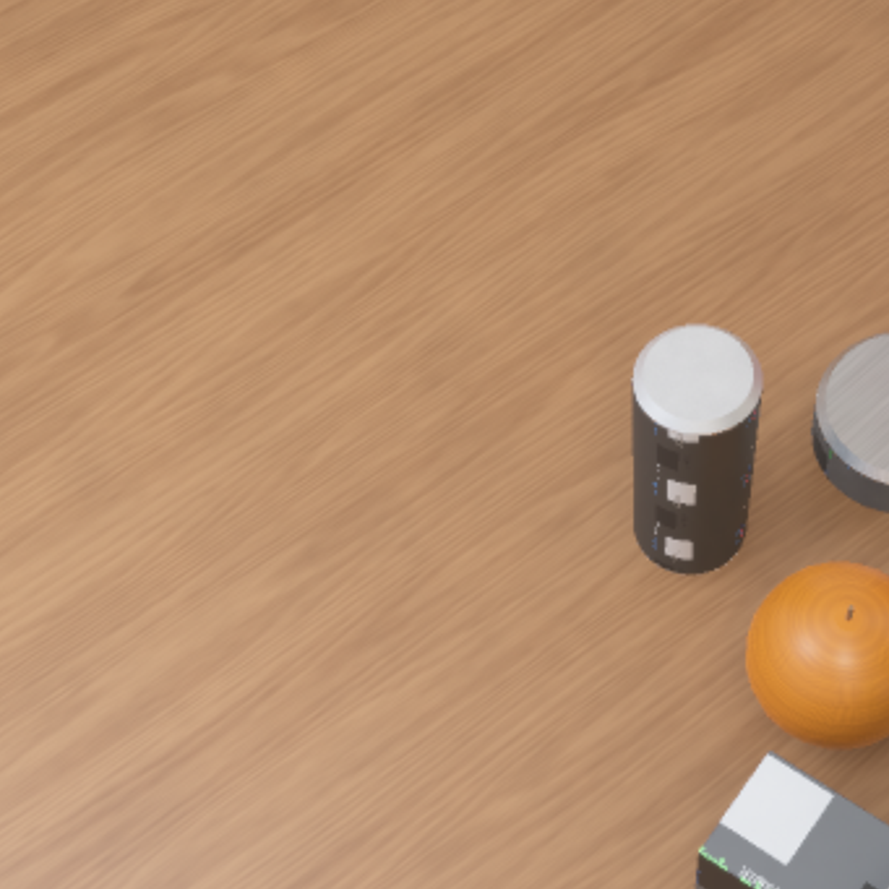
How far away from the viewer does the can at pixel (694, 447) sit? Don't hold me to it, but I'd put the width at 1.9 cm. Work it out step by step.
Actual span ≈ 5.0 cm
Edges: (634, 449), (754, 449)
Apparent span = 754 − 634 = 120 px
Focal length ≈ 1840 px
Distance from the camera = focal length × actual span ÷ apparent span = 1840 × 5.0 ÷ 120 = 76.7 cm
